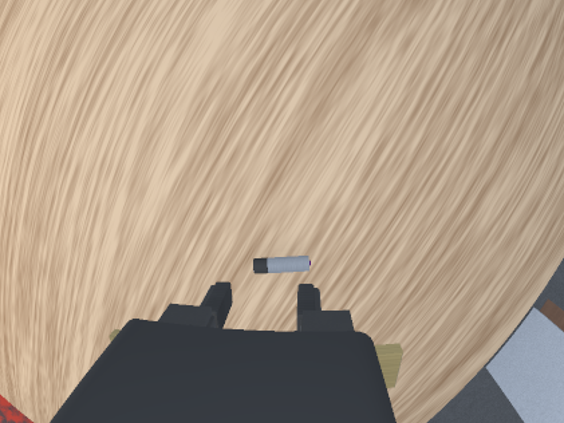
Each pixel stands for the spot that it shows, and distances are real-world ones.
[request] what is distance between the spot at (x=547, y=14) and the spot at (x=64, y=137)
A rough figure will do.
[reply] 54 centimeters.
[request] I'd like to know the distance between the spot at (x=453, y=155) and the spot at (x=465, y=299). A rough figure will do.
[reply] 16 centimeters.
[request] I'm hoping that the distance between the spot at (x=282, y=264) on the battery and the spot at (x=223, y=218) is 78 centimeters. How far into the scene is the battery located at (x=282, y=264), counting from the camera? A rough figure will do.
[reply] 28 centimeters.
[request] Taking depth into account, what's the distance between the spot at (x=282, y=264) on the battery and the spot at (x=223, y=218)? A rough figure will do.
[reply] 7 centimeters.
